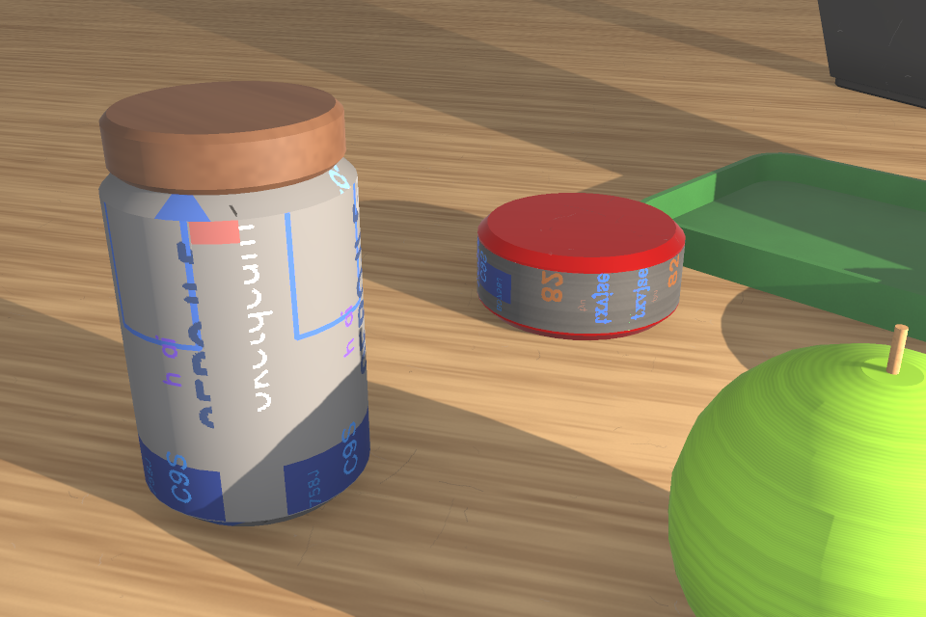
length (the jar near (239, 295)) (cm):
12.4
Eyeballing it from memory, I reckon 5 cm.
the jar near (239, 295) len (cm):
12.4
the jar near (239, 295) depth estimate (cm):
24.7
